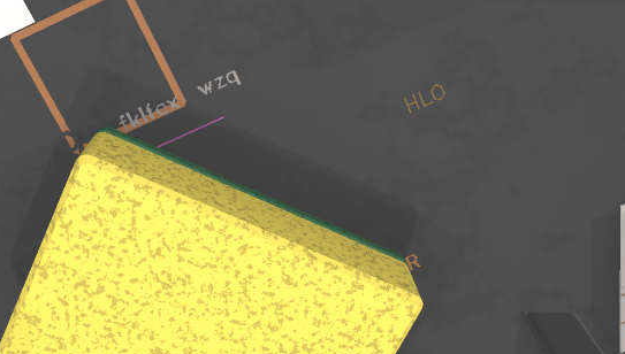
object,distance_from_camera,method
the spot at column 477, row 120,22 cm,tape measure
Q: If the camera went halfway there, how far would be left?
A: 11 cm
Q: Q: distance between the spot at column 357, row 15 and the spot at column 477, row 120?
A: 4.4 cm
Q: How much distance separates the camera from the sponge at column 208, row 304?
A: 20 cm
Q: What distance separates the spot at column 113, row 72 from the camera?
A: 21 cm
